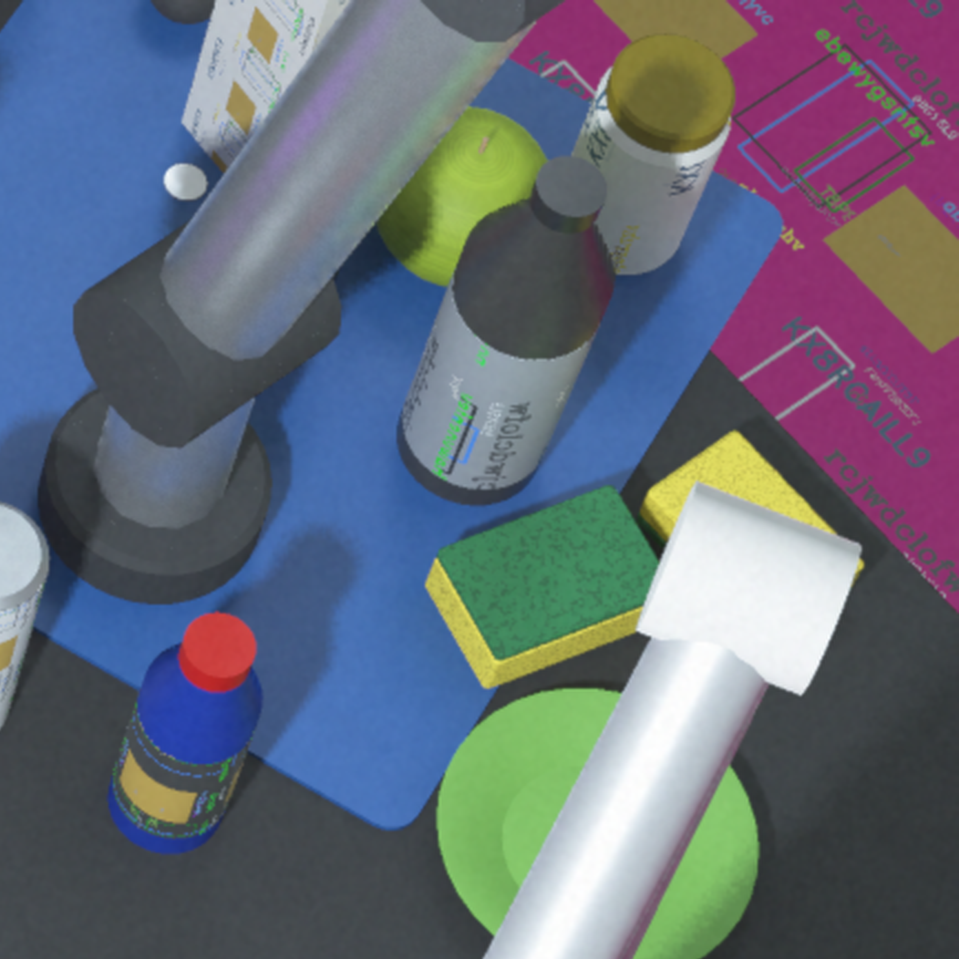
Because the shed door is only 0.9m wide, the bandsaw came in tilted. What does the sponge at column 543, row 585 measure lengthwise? ~0.1m
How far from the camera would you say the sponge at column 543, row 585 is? ~2.39m
